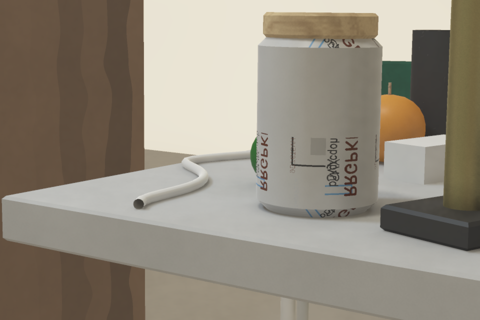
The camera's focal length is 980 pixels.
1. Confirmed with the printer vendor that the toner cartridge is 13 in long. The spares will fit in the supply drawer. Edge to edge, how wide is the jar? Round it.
3 in
